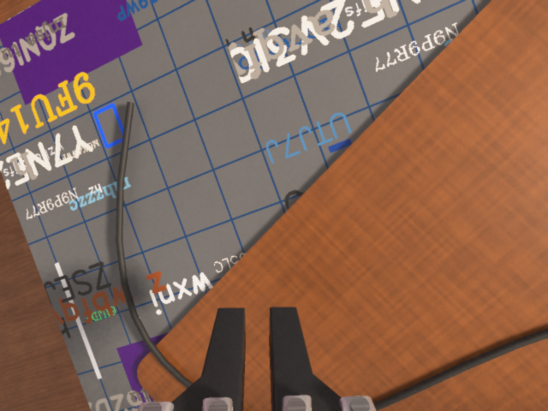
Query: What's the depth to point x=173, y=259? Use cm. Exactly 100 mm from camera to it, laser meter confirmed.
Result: 10
